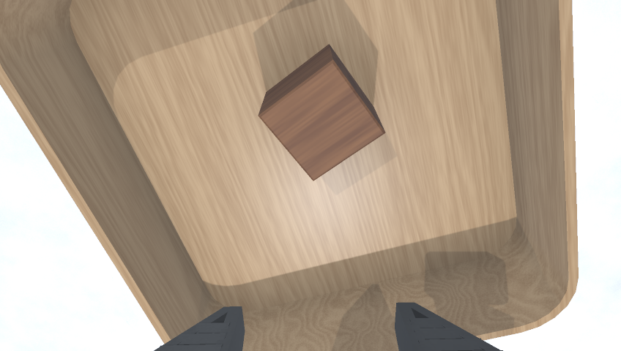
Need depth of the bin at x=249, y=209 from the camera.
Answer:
The z-distance from the camera to the bin at x=249, y=209 is 33.5 cm.
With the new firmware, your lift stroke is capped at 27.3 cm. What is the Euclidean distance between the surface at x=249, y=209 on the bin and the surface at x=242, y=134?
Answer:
The 3D distance between the surface at x=249, y=209 on the bin and the surface at x=242, y=134 comes to 6.3 cm.
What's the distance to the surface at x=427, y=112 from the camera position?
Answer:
Seen from the camera, the surface at x=427, y=112 lies at a depth of 29.9 cm.
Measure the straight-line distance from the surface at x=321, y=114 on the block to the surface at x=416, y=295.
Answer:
A straight line from the surface at x=321, y=114 on the block to the surface at x=416, y=295 would be 18.1 cm long.
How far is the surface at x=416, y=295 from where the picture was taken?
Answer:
The camera is separated from the surface at x=416, y=295 by 34.1 cm.
